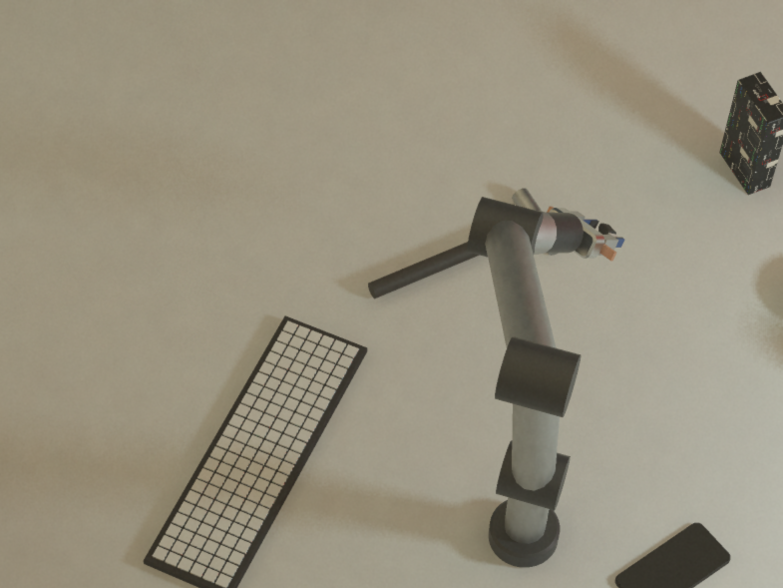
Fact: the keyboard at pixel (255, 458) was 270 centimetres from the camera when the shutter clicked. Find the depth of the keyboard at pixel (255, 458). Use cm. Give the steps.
Depth ≈ 270.0 cm, as given
So the depth is 270.0 cm.
